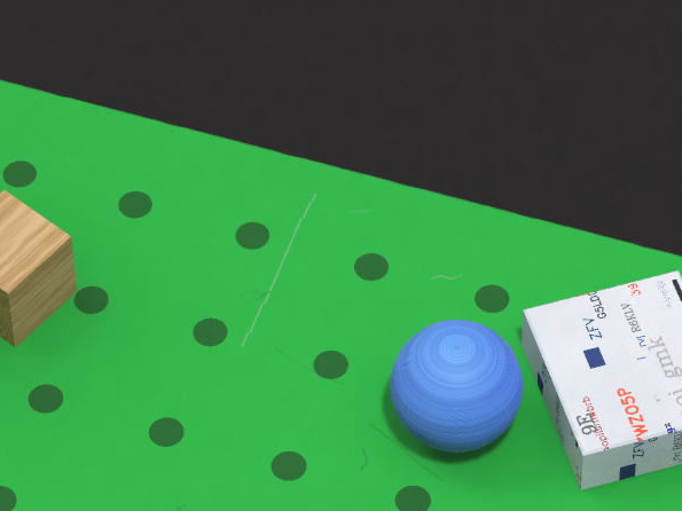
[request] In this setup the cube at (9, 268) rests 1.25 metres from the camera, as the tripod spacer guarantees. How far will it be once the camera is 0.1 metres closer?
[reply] 1.15 metres
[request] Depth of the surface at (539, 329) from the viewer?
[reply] approx. 1.24 metres
